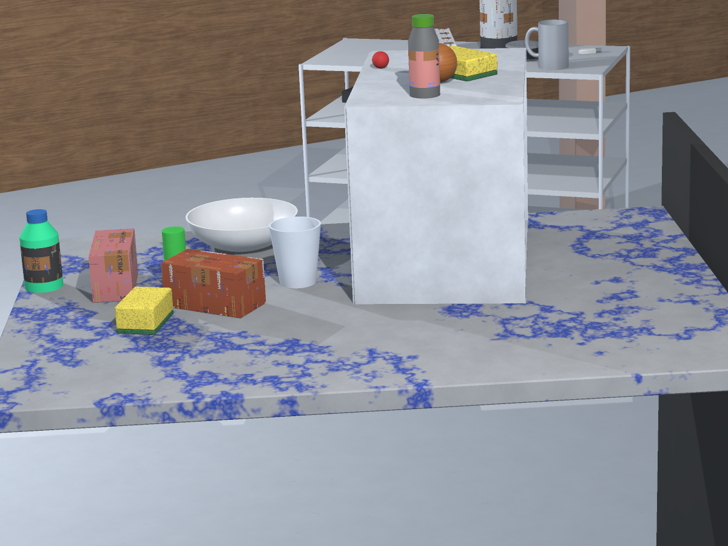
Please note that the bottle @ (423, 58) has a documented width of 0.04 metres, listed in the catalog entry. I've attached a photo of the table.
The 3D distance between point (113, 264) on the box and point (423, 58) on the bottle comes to 0.51 metres.
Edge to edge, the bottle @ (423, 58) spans 0.04 metres.
